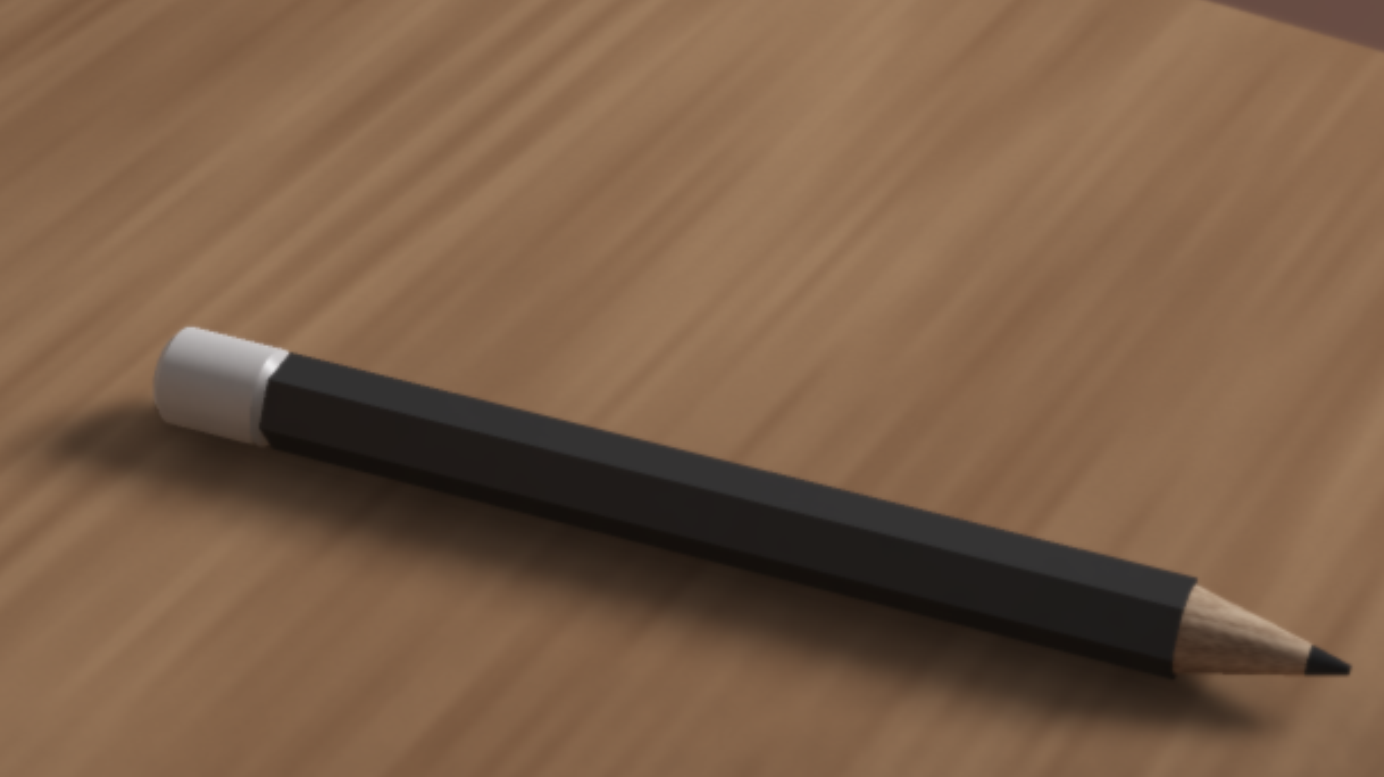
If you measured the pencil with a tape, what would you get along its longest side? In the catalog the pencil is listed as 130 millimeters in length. 130 millimeters.
